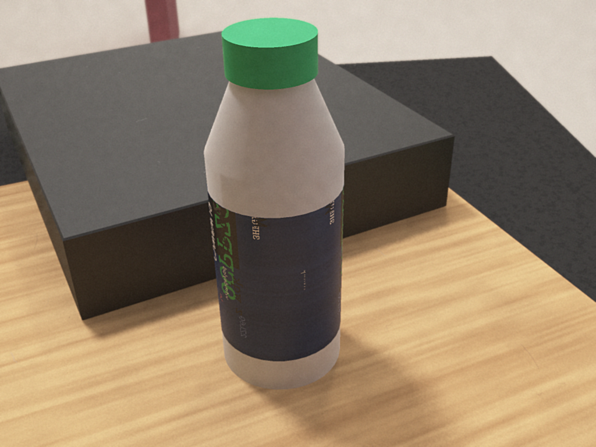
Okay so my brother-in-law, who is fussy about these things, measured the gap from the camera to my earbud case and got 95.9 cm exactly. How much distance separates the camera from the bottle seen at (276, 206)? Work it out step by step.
True size ≈ 4.6 cm
Endpoints: (209, 203), (343, 203)
Size in pixels = 343 - 209 = 134 px
Focal length ≈ 680 px
Distance = focal length · true size / size in pixels = 680 · 4.6 / 134 = 23.3 cm
